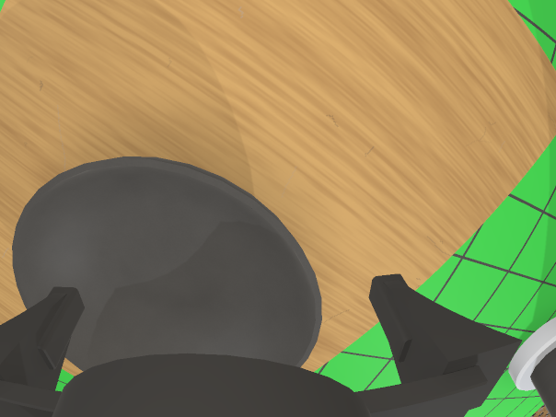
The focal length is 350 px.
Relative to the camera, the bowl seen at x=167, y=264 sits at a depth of 190mm.
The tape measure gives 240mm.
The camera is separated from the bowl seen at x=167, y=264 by 240mm.
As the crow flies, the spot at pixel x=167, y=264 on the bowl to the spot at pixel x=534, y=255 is 315mm.
